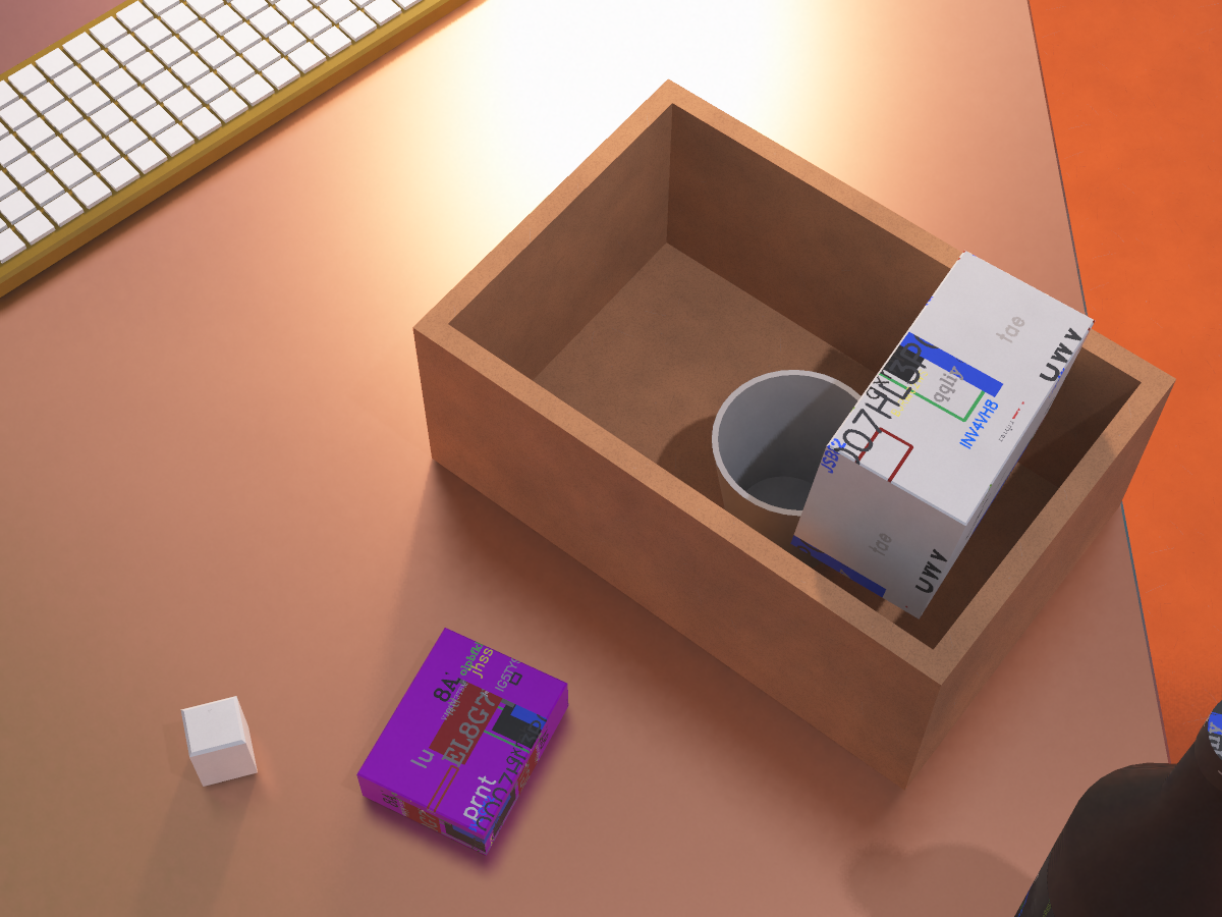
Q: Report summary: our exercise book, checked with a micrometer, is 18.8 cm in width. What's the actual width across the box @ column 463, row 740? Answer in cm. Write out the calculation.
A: Distance ~ 93.4 cm
Opposite edges: (399, 703), (529, 775)
Apparent size = sqrt((529 - 399)**2 + (775 - 703)**2) = 149 px
Focal length ~ 1970 px
True size = distance * apparent size / focal length = 93.4 * 149 / 1970 = 7.1 cm
